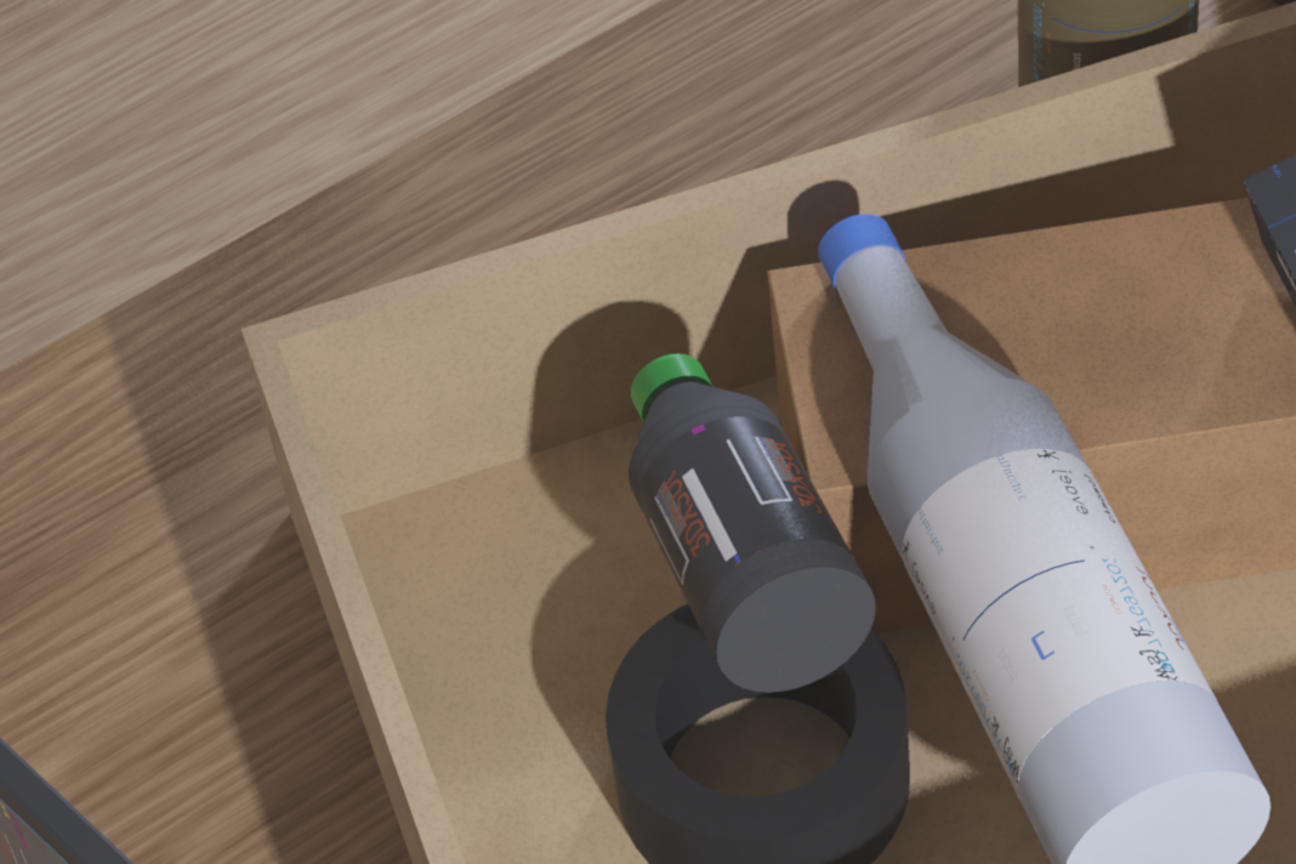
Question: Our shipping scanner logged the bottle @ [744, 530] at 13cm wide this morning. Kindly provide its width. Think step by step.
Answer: True size ~ 13.0 cm (as stated)
So the width is 13.0 cm.
